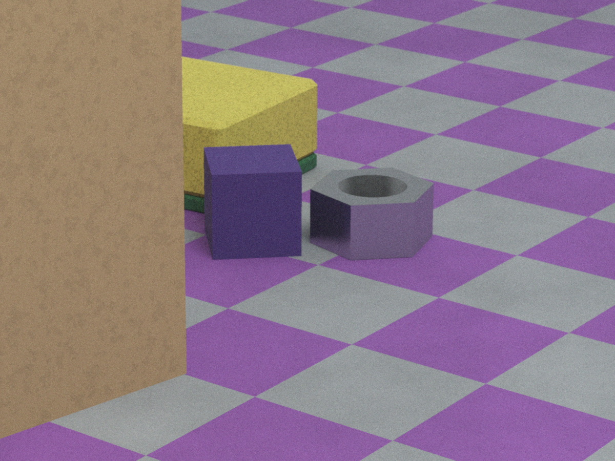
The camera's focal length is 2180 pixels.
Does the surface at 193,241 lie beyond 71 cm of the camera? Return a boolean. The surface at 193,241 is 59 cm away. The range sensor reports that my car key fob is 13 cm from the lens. false
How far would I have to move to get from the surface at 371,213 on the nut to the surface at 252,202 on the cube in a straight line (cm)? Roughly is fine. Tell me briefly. 3 cm
